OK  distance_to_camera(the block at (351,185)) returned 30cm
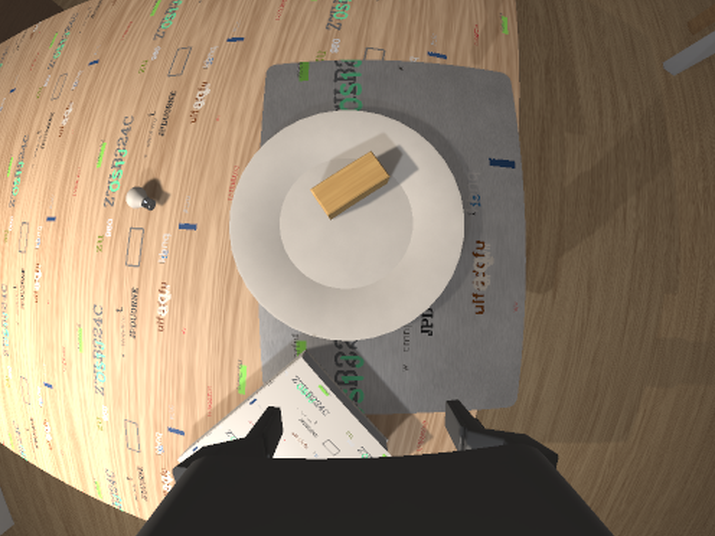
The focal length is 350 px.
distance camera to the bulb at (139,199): 31cm
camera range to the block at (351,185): 30cm
